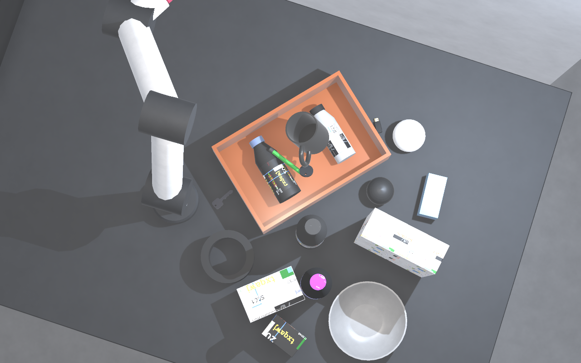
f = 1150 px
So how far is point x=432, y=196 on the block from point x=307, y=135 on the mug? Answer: 0.28 m
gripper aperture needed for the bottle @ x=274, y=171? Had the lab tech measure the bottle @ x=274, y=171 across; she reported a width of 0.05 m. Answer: 0.05 m
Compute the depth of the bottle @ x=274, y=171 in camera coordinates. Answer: 2.38 m
